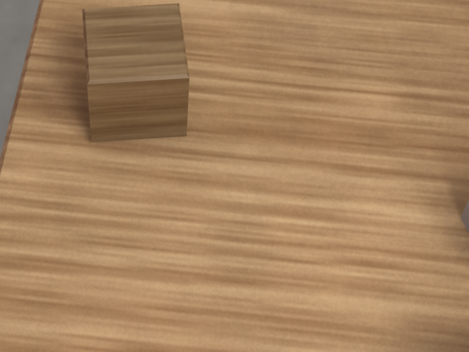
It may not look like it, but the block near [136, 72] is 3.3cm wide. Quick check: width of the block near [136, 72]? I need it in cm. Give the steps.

Physical span = 3.3 cm, as given
So the width is 3.3 cm.
